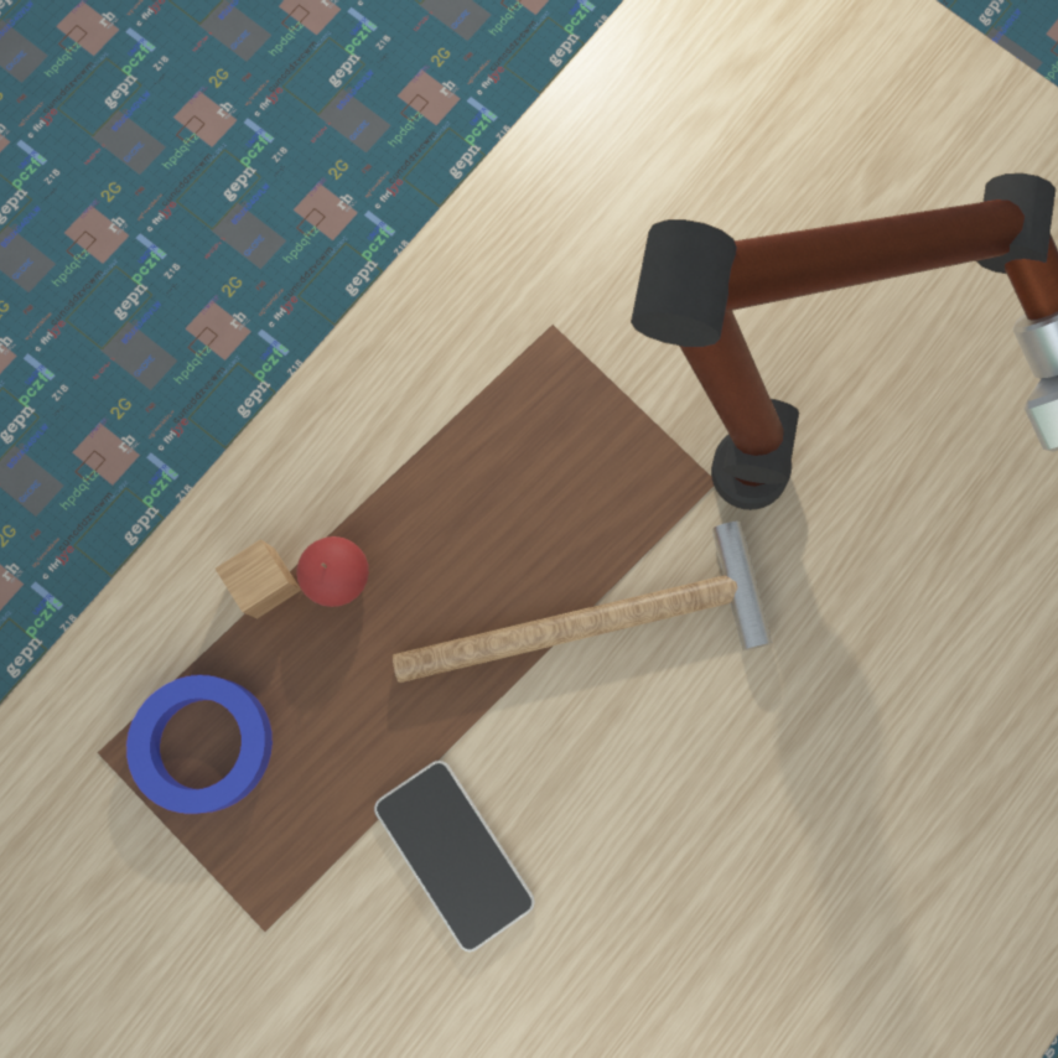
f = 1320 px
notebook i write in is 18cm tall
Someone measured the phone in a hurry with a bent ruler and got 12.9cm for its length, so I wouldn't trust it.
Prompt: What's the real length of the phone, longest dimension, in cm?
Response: 14.8cm

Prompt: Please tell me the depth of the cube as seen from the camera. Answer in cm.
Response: 111.2cm

